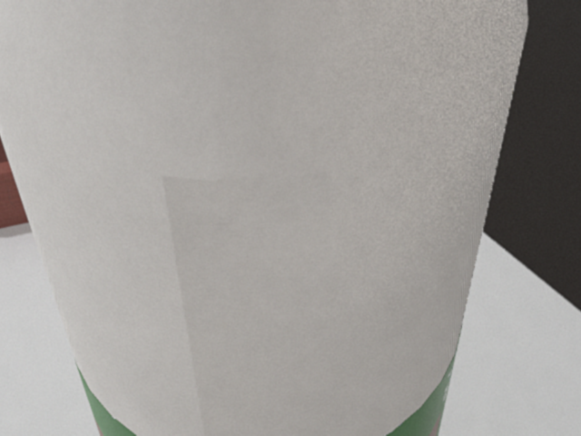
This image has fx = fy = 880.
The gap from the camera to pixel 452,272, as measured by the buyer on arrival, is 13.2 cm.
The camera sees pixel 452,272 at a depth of 13.2 cm.
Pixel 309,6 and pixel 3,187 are 29.1 cm apart.
